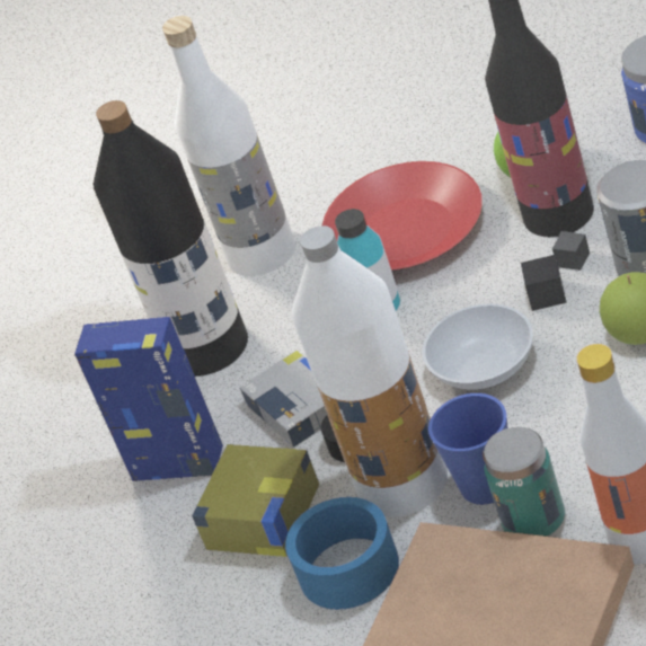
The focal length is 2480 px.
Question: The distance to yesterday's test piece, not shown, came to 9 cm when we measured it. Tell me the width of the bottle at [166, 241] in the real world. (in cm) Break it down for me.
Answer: Depth: about 241.1 cm
Opposite edges: (121, 253), (203, 219)
Size in the image = sqrt((203 - 121)^2 + (253 - 219)^2) = 89 px
Actual size = depth * size in the image / focal length = 241.1 * 89 / 2480 = 8.7 cm
